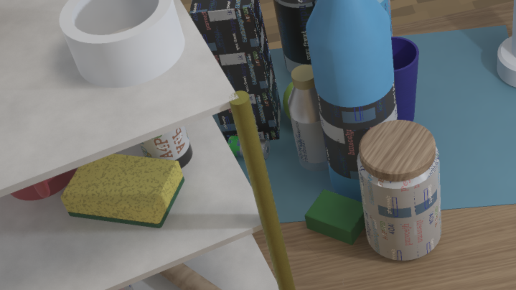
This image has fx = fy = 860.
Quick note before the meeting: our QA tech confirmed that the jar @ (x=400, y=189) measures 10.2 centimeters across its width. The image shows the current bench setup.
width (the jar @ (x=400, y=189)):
10.2 centimeters
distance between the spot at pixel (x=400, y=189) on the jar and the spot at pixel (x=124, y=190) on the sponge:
34.2 centimeters
